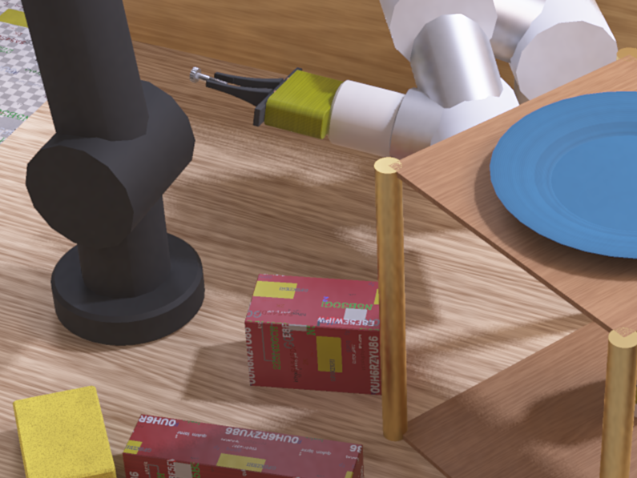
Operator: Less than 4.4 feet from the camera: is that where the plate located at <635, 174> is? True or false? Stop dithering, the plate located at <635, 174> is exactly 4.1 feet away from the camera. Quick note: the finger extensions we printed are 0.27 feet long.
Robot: true
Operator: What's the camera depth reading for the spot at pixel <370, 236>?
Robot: approximately 5.3 feet
